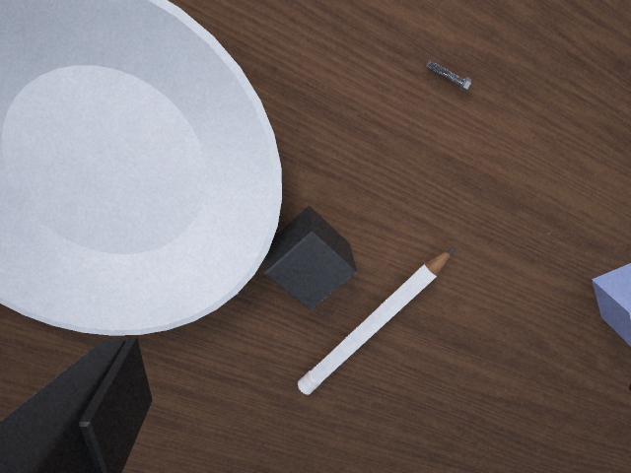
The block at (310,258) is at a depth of 7 inches.
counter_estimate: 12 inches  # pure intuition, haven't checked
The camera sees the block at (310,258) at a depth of 7 inches.
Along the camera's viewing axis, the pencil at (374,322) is 9 inches out.
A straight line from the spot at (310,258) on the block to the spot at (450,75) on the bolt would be 4 inches long.
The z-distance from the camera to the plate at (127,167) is 7 inches.
